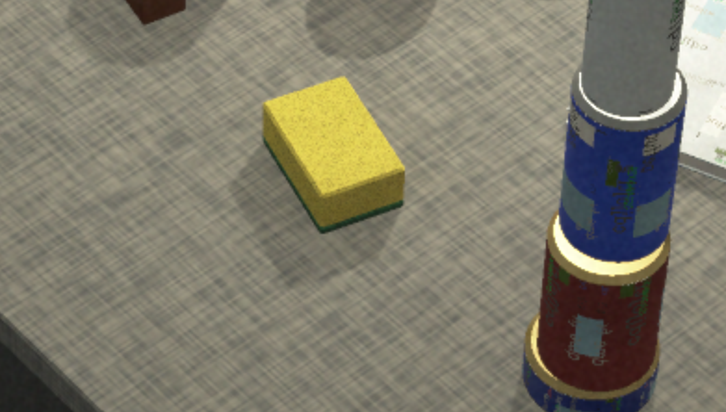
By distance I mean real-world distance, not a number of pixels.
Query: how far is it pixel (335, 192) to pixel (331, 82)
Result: 0.1 m.
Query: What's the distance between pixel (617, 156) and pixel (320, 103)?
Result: 0.35 m.
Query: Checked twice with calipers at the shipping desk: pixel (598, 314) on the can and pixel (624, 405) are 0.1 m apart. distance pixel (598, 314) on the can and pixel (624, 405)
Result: 0.1 m.
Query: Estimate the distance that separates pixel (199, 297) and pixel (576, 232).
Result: 0.3 m.
